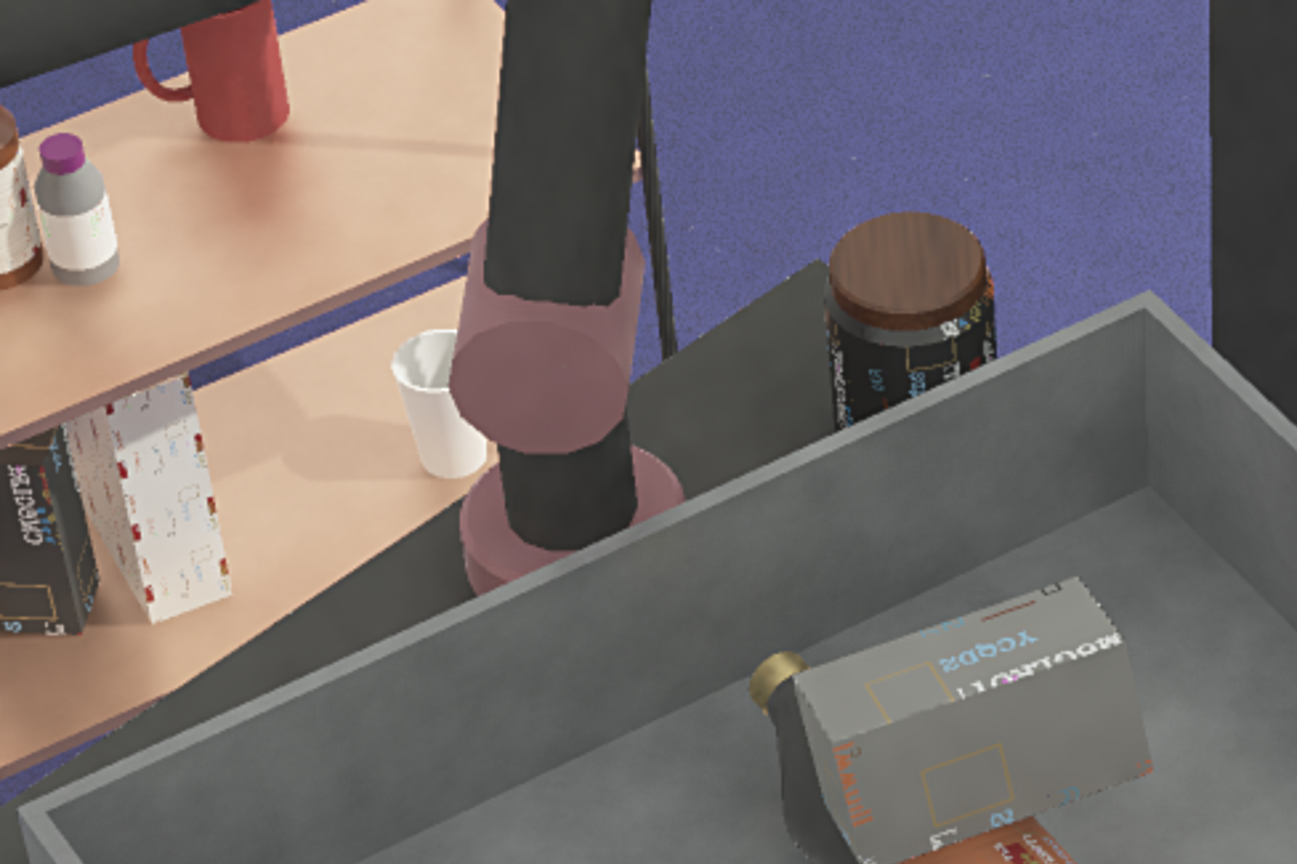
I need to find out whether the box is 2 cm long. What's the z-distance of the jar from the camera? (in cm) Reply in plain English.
The jar has a depth from the camera of 244 cm.
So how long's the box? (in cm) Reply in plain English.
The true length of the box, not its pixel size, is 14 cm.
